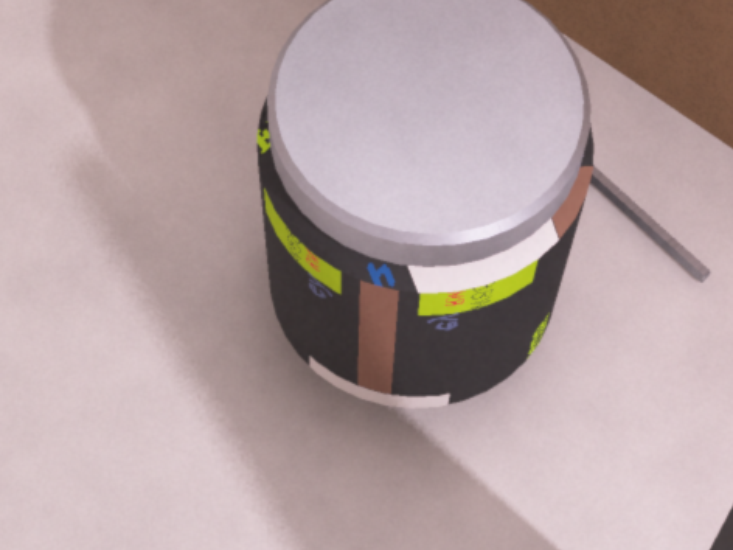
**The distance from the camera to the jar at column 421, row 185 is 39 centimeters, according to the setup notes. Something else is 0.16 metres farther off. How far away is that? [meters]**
0.55 metres.

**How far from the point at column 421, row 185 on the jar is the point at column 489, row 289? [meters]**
About 0.037 metres.

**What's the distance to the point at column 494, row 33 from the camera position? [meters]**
About 0.411 metres.

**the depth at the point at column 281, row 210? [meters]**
About 0.41 metres.

